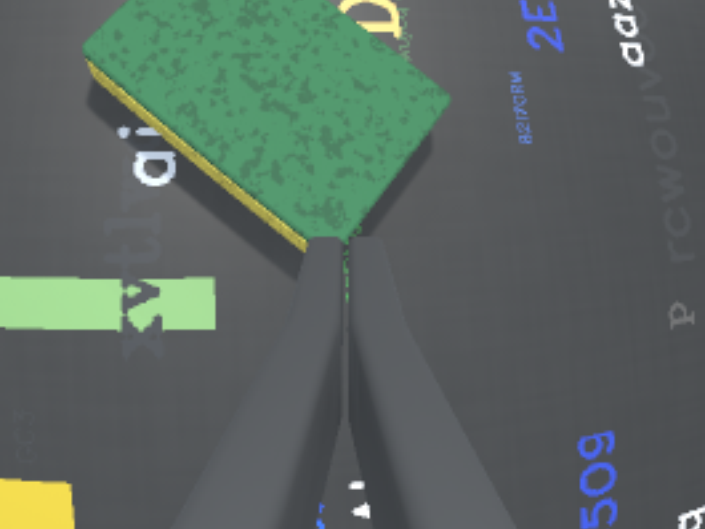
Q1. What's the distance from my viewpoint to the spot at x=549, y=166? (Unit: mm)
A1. 255 mm

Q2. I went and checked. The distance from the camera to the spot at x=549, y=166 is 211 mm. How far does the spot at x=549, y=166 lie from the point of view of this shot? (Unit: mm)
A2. 211 mm

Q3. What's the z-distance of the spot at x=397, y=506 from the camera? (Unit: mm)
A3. 52 mm

